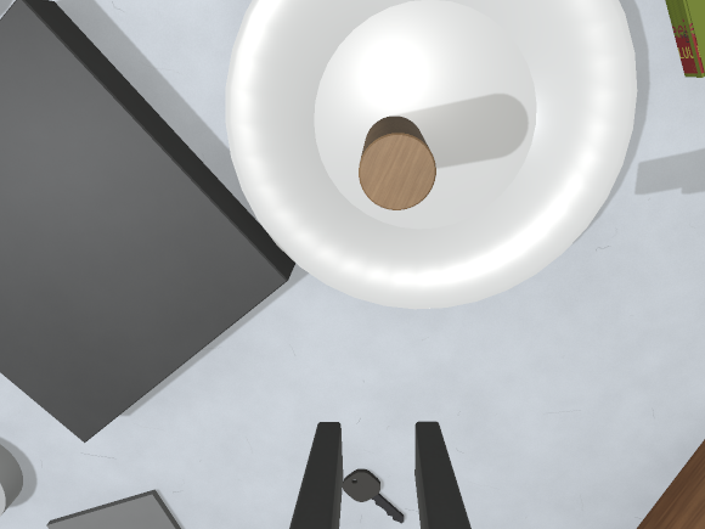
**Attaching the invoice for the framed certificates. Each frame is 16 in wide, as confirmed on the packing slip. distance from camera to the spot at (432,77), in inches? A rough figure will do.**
10

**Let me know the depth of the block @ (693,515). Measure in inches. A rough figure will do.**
13

